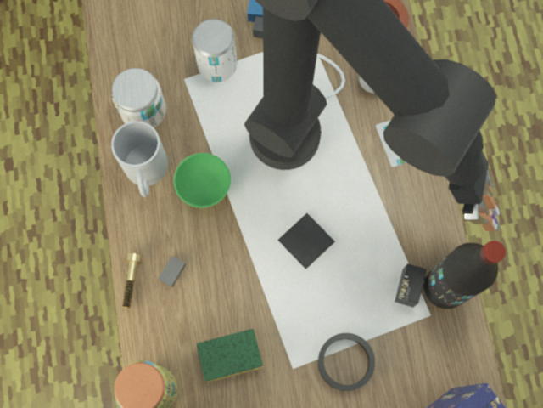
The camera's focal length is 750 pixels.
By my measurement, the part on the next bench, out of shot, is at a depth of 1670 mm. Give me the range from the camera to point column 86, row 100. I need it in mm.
about 2319 mm
